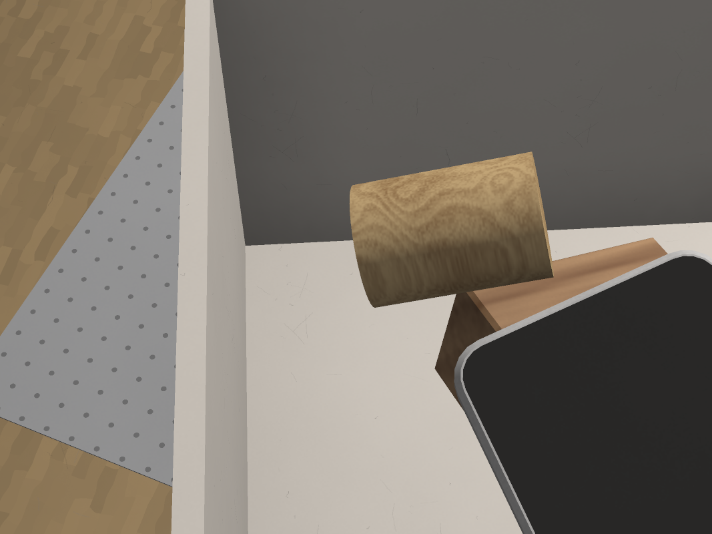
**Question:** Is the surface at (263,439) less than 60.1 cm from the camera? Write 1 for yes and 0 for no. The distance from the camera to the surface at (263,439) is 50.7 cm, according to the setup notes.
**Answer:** 1

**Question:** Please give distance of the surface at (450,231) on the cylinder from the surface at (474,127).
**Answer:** 12 cm

